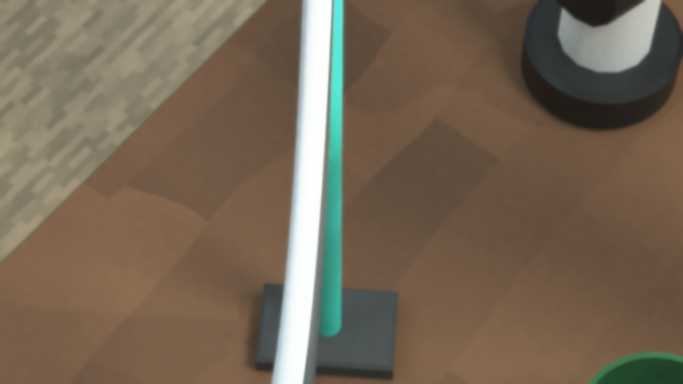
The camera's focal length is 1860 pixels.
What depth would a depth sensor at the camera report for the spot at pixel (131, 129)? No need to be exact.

Roughly 1.96 meters.

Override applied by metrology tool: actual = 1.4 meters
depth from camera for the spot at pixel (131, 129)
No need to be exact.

1.4 meters.

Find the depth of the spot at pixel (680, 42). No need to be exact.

Roughly 0.8 meters.

